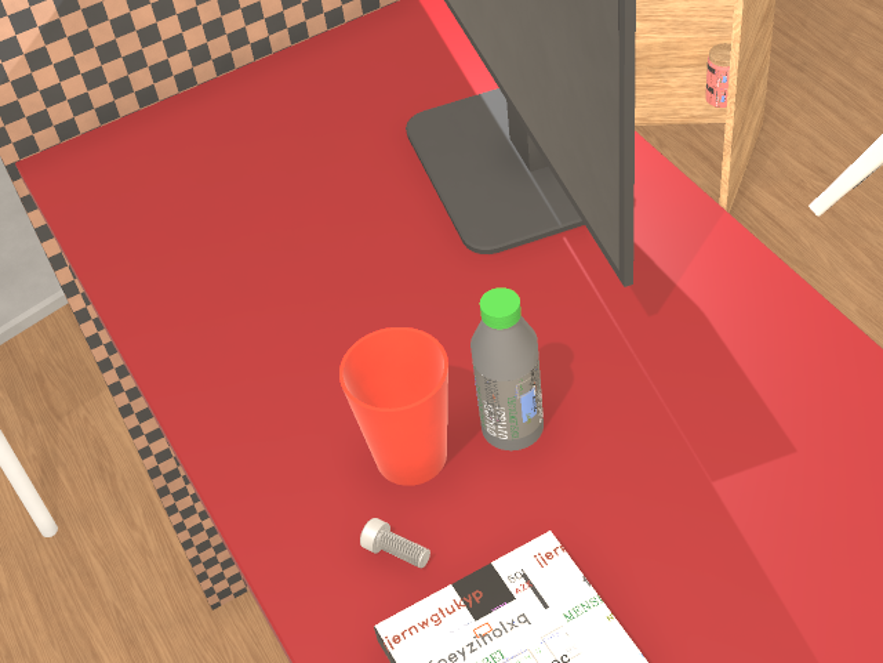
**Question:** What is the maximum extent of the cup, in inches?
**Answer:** 5 inches

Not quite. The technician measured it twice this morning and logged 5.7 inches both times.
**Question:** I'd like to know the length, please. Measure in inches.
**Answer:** 5.7 inches

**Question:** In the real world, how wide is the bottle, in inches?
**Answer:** 2.2 inches

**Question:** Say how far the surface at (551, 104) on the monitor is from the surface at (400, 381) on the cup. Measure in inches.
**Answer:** 11.8 inches

